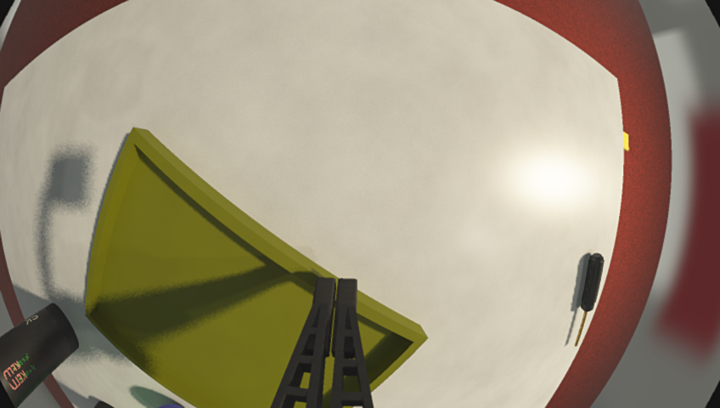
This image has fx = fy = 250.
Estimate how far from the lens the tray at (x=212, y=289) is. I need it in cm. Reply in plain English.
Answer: The depth at the tray at (x=212, y=289) is 11.4cm.
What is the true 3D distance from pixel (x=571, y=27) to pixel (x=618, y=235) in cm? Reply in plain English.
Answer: Pixel (x=571, y=27) and pixel (x=618, y=235) are 158.1cm apart.
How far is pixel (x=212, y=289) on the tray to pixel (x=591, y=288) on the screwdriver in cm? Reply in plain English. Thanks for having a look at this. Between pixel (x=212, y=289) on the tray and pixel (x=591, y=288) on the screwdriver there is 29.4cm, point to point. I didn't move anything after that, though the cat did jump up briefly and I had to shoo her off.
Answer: Going straight from pixel (x=212, y=289) on the tray to pixel (x=591, y=288) on the screwdriver covers 29.4cm.
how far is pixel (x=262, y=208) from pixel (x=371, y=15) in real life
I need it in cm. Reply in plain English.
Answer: Straight-line distance, pixel (x=371, y=15) to pixel (x=262, y=208): 11.7cm.
